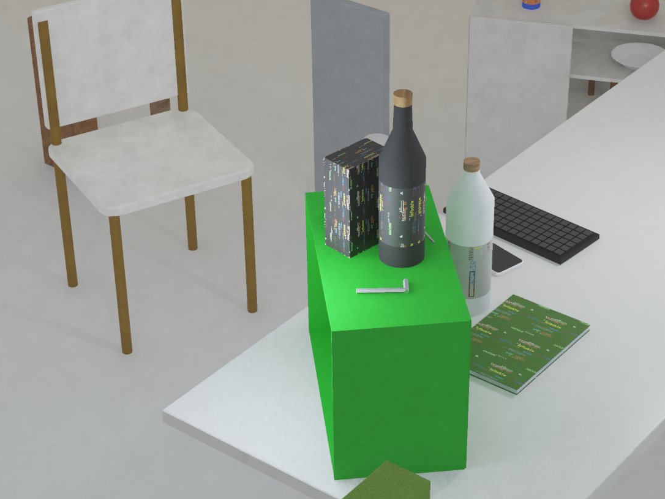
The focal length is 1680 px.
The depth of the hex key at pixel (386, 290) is 269 centimetres.
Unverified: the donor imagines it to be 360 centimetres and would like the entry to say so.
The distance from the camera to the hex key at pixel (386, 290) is 269 centimetres.
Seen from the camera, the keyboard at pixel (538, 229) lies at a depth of 338 centimetres.
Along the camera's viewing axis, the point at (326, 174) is 274 centimetres out.
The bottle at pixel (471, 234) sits 306 centimetres from the camera.
